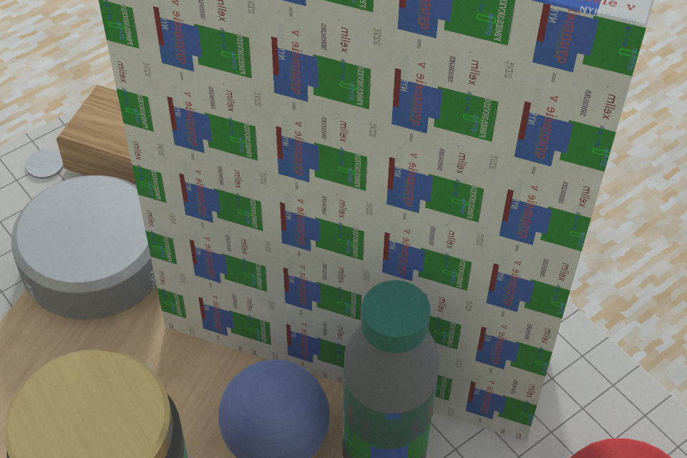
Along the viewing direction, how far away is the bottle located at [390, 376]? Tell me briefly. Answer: Roughly 511 millimeters.
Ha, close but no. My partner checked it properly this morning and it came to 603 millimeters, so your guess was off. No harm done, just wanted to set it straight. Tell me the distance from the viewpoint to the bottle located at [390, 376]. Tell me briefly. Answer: 603 millimeters, as you mentioned.
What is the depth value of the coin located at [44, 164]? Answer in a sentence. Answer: That's 853 millimeters.
